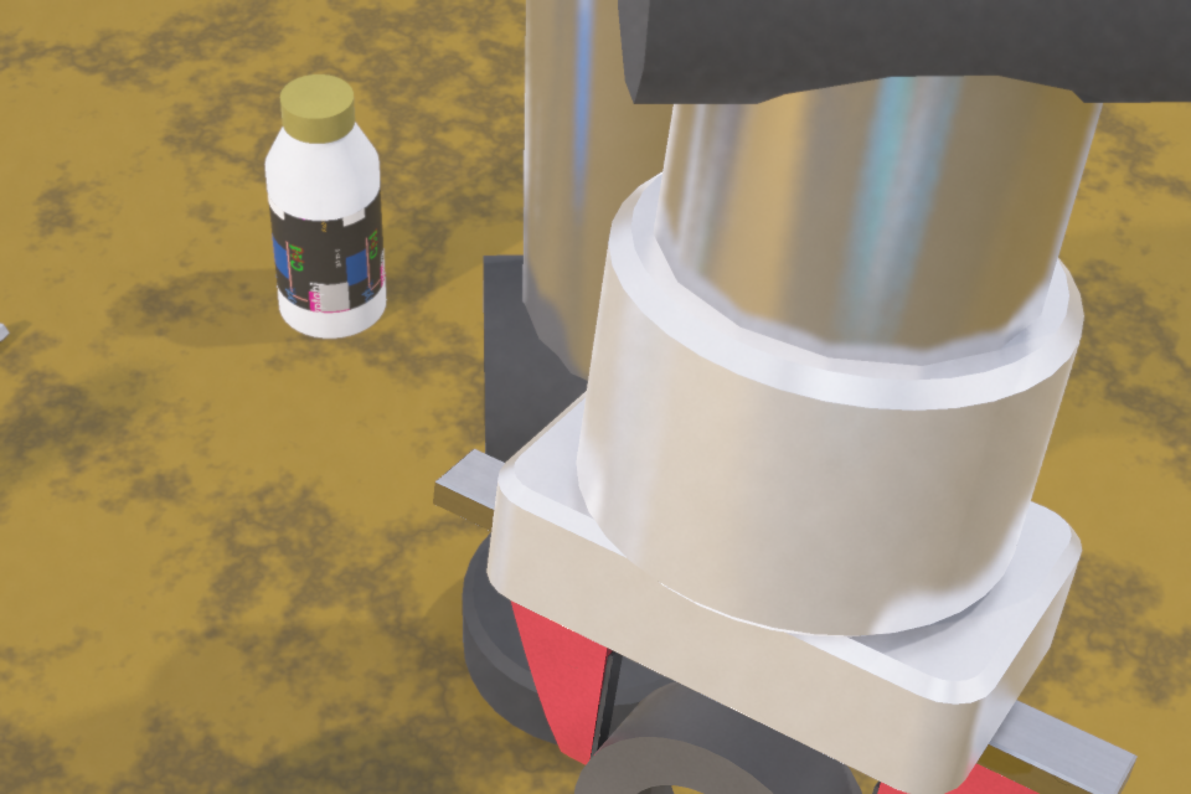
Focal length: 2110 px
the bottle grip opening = 46 millimetres.
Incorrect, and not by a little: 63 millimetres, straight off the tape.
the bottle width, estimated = 63 millimetres.
